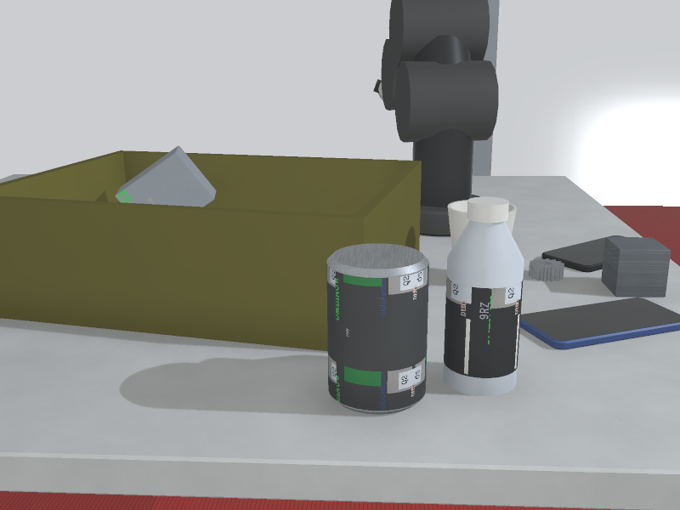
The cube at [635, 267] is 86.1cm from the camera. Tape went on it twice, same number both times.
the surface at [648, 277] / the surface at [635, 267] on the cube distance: 2cm.
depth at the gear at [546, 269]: 92.4cm.
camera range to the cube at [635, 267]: 86.1cm.
